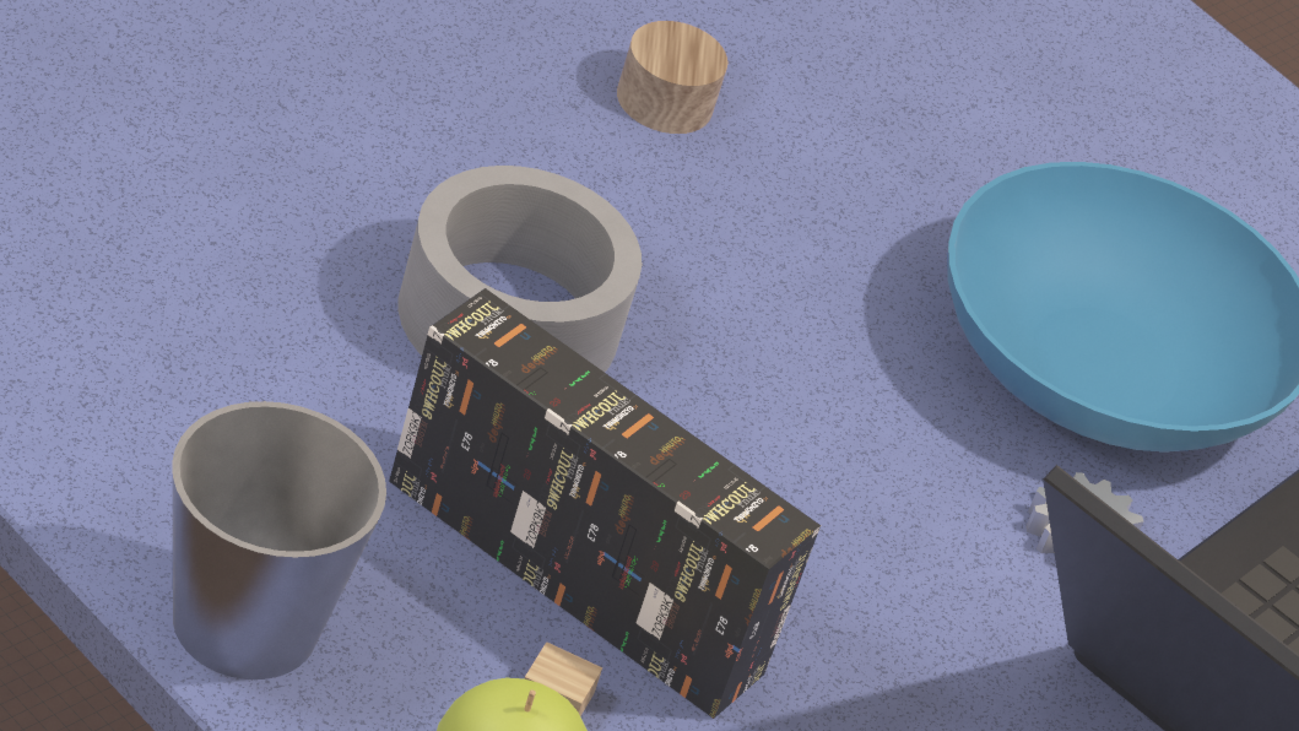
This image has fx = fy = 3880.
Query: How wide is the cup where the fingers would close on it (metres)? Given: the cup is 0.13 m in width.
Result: 0.13 m
